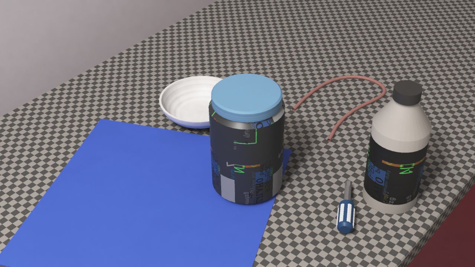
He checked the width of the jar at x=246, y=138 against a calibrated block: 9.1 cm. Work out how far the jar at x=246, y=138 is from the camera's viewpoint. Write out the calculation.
Real span ≈ 9.1 cm, as given
Edge pixels: (210, 138), (283, 138)
Apparent span = 283 - 210 = 73 px
Focal length ≈ 660 px
Depth = focal length * real span / apparent span = 660 * 9.1 / 73 = 82.3 cm
